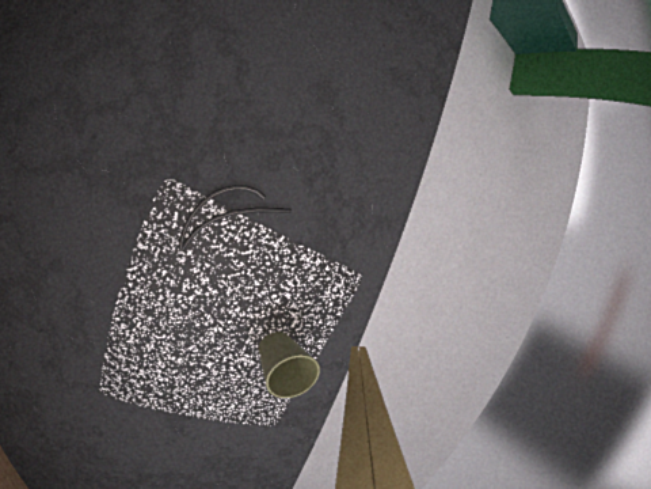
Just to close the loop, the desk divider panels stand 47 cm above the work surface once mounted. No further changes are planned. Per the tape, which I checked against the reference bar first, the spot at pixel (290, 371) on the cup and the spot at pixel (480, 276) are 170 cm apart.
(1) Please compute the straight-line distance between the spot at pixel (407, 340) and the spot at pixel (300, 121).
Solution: It comes to 144.8 cm.
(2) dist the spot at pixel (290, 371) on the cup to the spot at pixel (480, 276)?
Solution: From what you told me, 170 cm.
